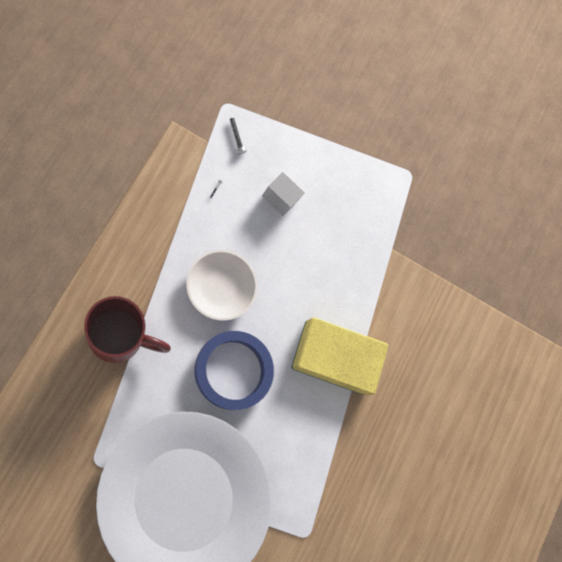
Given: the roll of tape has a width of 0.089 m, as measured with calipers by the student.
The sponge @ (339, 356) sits 0.757 m from the camera.
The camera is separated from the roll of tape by 0.757 m.
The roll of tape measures 0.089 m across.
